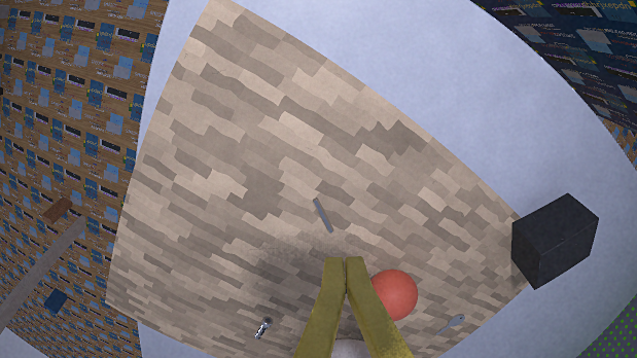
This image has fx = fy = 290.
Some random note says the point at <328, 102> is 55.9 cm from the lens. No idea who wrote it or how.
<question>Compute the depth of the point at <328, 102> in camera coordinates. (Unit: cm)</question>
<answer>around 20.2 cm</answer>
